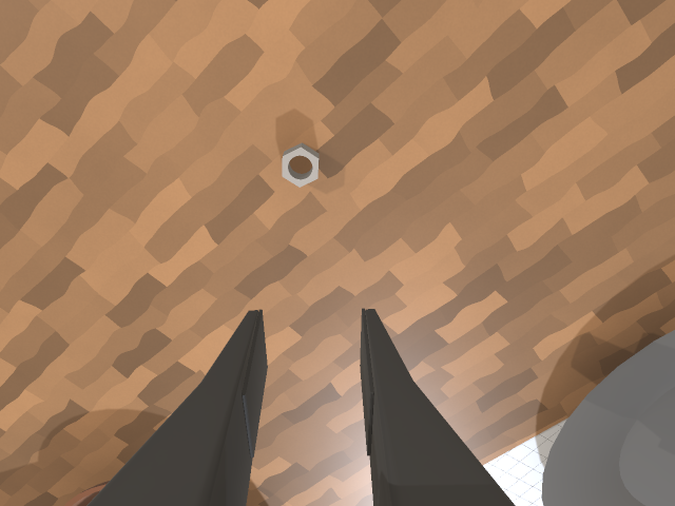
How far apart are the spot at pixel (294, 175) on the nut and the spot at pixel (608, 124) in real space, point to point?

roughly 114 mm

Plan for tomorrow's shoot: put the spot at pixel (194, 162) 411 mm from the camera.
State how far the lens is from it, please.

roughly 177 mm

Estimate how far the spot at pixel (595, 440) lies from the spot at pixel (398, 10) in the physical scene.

roughly 210 mm

